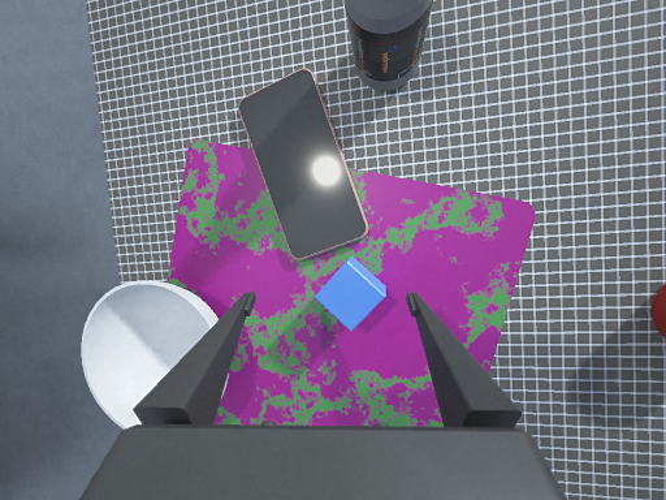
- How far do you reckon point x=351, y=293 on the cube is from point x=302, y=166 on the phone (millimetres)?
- approximately 117 millimetres
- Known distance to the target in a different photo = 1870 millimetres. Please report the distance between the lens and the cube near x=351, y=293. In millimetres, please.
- approximately 211 millimetres
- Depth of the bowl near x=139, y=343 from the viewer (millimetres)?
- approximately 282 millimetres
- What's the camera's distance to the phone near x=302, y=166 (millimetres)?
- approximately 242 millimetres
